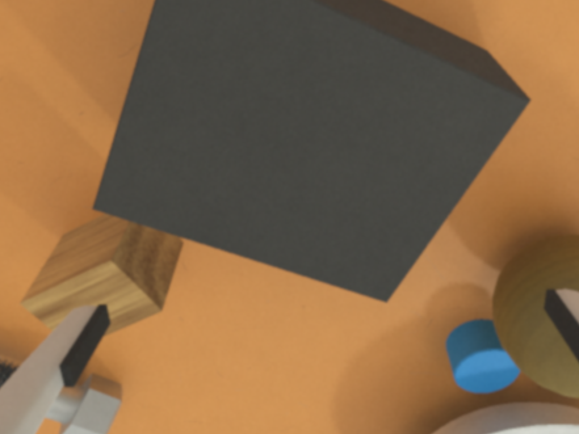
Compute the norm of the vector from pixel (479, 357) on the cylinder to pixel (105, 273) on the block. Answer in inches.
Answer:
7.4
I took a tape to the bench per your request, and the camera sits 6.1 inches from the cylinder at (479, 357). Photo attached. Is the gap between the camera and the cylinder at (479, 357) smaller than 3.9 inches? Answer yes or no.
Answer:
No.
